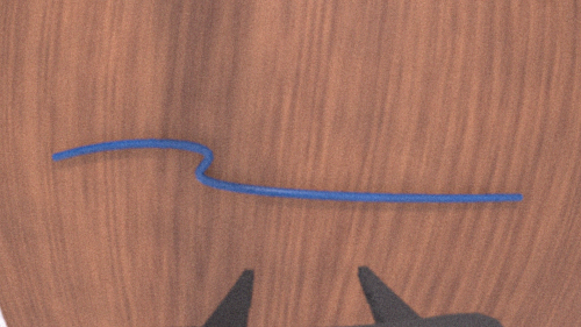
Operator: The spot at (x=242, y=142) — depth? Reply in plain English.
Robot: About 22.6 cm.
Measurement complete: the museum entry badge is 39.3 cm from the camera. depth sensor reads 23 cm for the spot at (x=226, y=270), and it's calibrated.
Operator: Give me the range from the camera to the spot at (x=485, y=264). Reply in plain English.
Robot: 23.7 cm.
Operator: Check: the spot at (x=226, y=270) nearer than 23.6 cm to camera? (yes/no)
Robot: Yes.
